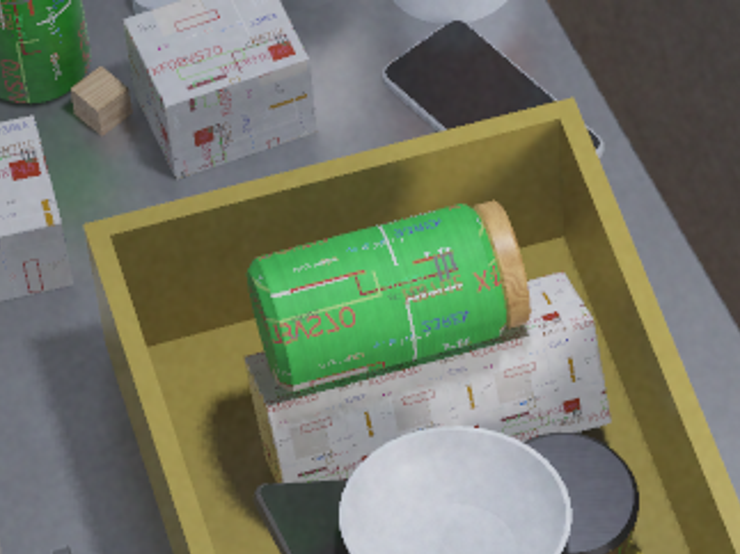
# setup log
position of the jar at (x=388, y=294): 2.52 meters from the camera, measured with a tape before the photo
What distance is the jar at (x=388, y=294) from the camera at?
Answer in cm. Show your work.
Distance ~ 252.0 cm, as given
No estimate is needed, so the answer is 252.0 cm.
